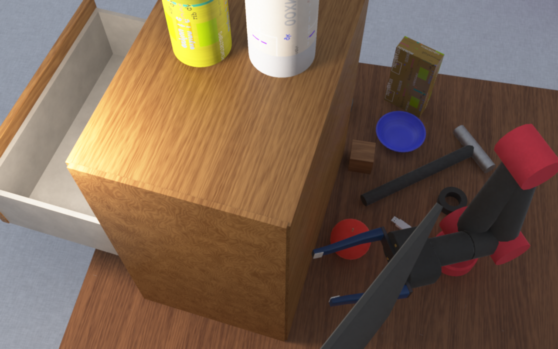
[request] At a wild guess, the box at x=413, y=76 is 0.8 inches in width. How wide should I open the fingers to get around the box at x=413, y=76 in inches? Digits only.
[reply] 3.7
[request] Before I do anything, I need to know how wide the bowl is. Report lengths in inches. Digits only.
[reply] 4
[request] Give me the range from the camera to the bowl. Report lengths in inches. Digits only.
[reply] 51.1
